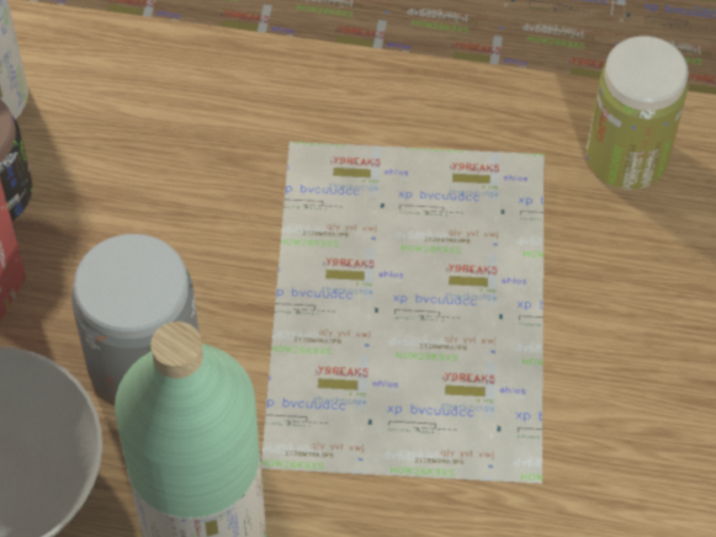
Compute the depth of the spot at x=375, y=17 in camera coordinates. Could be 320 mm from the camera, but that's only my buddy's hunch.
Around 2579 mm

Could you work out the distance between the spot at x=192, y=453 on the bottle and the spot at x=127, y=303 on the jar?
Around 218 mm

